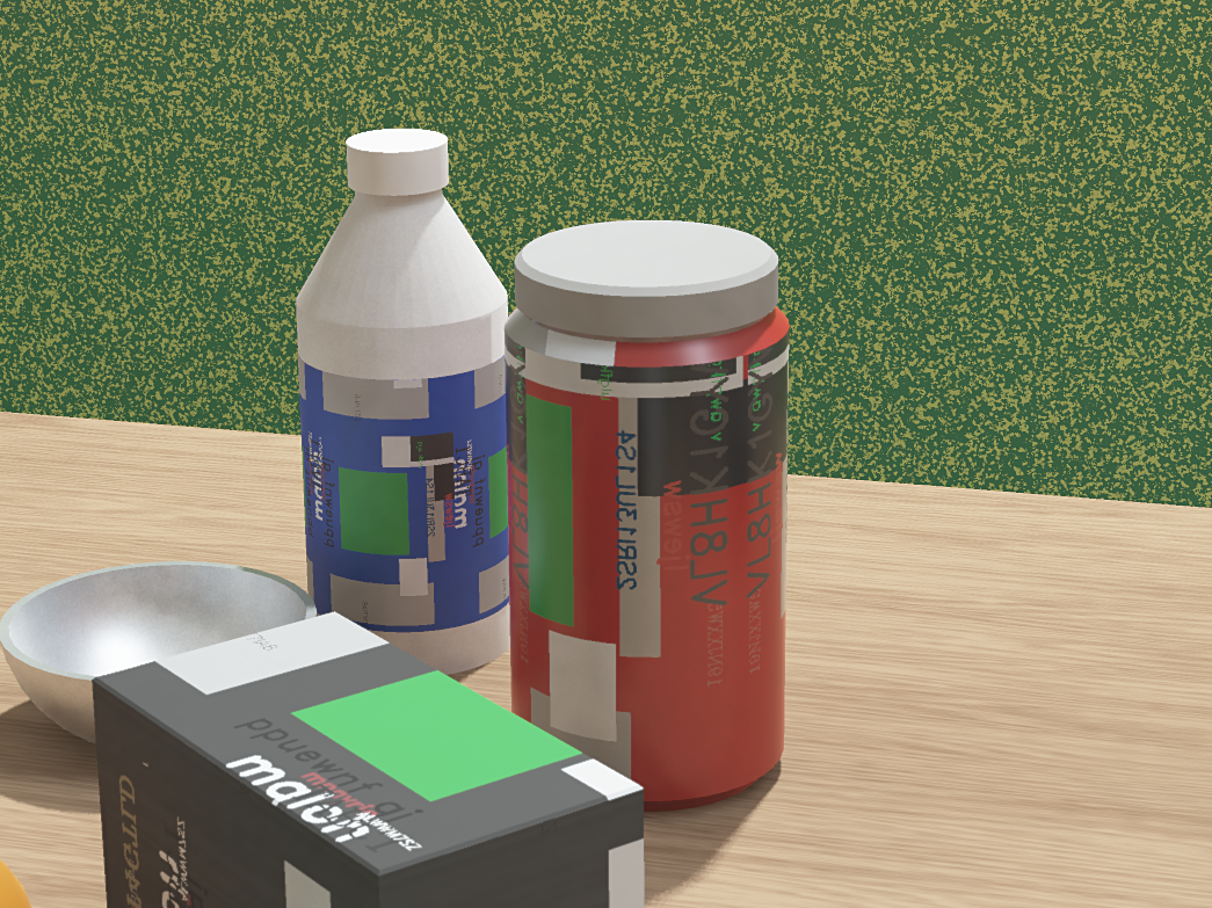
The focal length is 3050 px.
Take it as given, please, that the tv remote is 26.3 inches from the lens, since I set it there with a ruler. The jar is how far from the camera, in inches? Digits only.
31.3
